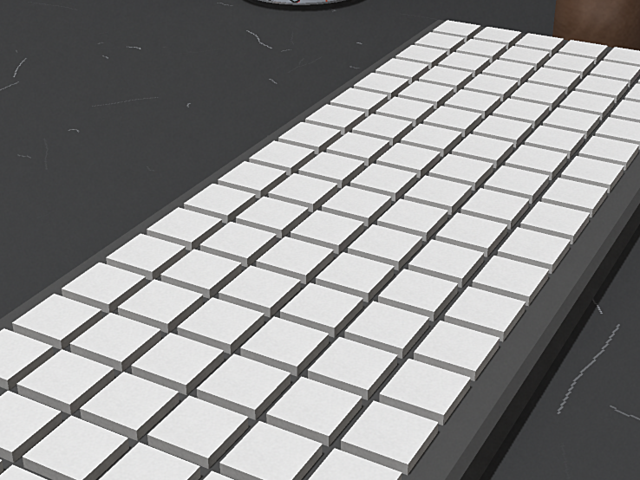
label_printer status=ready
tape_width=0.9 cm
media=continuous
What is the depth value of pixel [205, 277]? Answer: The camera is 30 cm from pixel [205, 277].
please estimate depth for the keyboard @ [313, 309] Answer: Depth: 28.6 cm.
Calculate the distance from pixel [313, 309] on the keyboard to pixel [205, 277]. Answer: I'd say 3.3 cm.
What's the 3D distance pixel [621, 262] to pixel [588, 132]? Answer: I get 6.6 cm.
